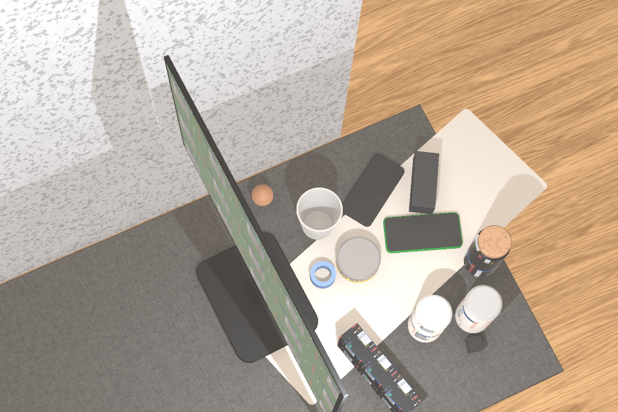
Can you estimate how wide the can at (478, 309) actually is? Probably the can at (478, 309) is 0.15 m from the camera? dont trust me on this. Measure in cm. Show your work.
Depth: about 184.8 cm
Edge pixels: (465, 296), (491, 322)
Size in pixels = sqrt((491 - 465)^2 + (322 - 296)^2) = 37 px
Focal length: about 1030 px
Physical size = depth * size in pixels / focal length = 184.8 * 37 / 1030 = 6.6 cm
